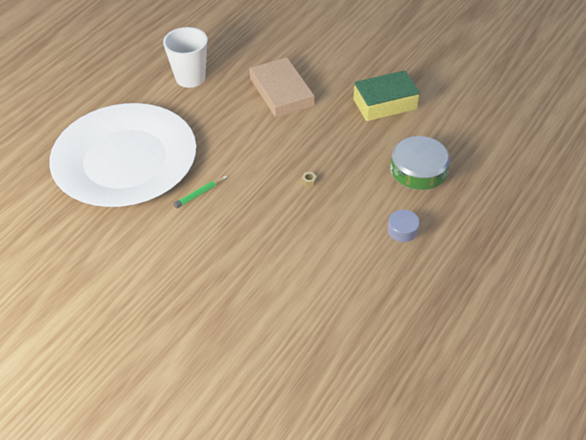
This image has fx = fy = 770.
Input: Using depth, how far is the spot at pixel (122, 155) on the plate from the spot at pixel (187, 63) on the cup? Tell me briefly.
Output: Roughly 7.3 inches.
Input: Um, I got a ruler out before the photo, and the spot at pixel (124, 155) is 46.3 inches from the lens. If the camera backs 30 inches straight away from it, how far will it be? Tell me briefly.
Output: Going by the figure you gave, it's 76.3 inches.
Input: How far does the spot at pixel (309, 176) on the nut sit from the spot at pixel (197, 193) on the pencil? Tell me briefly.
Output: It comes to 6.6 inches.
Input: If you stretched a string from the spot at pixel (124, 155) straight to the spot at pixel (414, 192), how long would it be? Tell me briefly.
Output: It comes to 17.3 inches.
